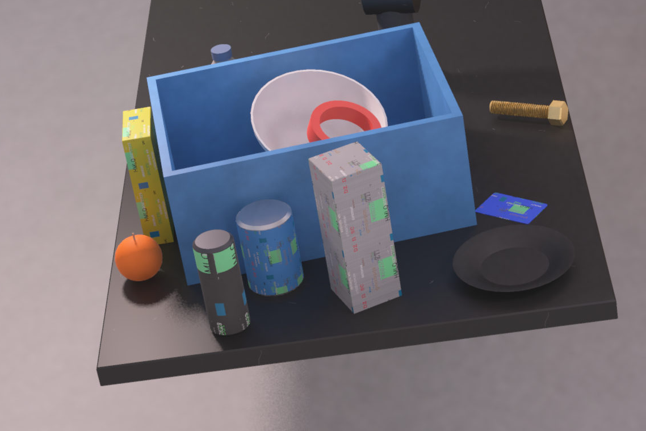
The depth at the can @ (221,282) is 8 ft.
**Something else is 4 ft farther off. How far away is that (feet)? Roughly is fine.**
That comes to 12 ft.

